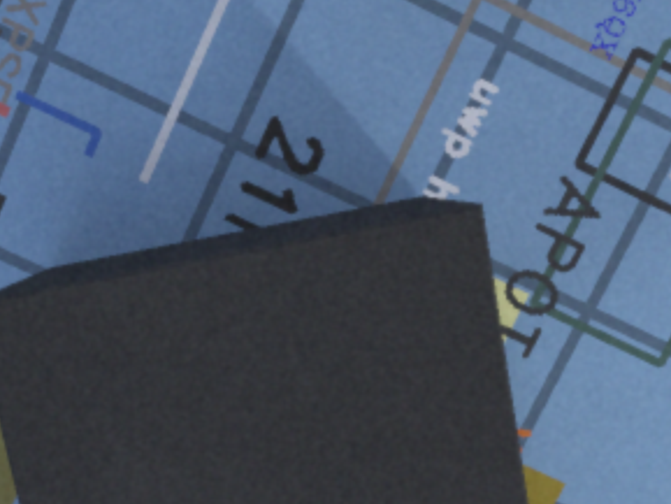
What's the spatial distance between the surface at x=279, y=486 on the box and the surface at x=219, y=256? 43 mm.
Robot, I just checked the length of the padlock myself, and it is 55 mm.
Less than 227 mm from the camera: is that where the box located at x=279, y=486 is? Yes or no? Yes.
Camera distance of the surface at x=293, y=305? 161 mm.
